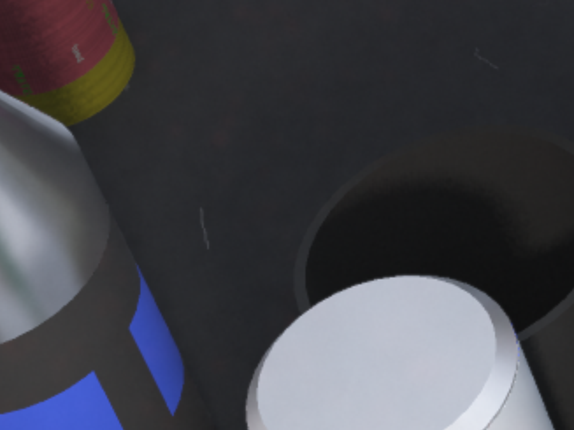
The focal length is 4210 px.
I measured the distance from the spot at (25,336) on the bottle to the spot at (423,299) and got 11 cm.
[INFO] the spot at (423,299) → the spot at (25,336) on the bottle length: 11 cm
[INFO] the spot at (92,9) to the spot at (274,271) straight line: 11.4 cm
